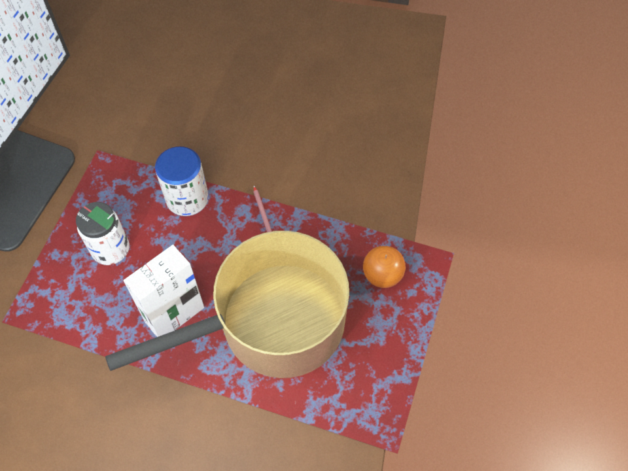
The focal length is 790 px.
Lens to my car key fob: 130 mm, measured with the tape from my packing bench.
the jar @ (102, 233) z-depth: 1224 mm
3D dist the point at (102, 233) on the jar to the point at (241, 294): 239 mm
